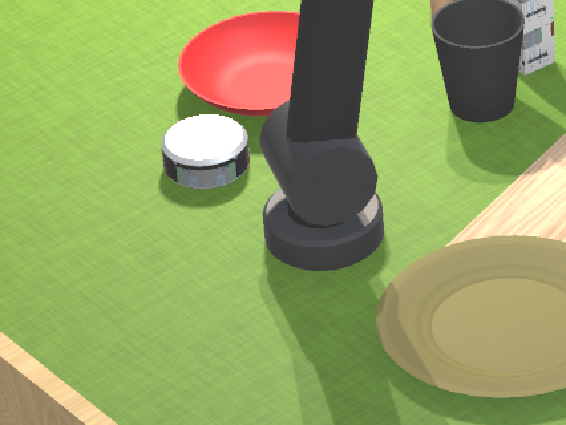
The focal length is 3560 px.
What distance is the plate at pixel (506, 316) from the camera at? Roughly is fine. 11 ft
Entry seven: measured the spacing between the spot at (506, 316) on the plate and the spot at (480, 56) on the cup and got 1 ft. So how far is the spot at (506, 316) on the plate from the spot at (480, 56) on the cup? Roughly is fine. 1 ft
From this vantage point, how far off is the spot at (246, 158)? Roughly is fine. 11 ft
